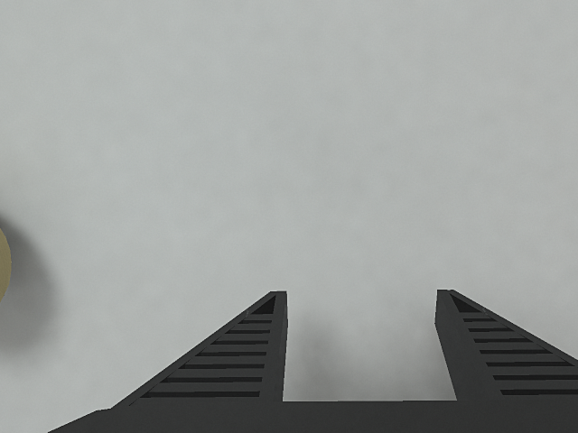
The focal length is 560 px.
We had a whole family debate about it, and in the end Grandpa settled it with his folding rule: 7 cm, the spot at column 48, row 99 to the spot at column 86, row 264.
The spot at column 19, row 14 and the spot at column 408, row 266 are 18 cm apart.
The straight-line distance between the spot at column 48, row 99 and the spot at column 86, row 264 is 7 cm.
